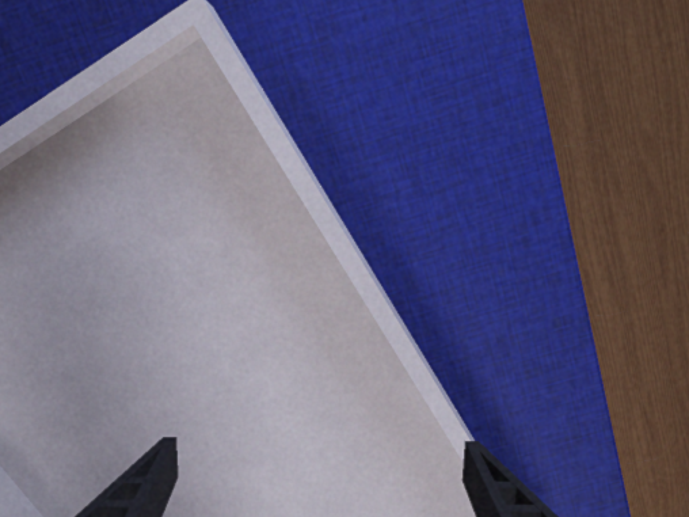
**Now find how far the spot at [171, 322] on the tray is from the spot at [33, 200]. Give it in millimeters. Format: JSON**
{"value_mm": 80}

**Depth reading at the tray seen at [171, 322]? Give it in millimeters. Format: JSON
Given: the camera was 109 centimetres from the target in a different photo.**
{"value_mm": 269}

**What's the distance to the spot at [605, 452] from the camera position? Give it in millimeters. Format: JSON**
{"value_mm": 299}

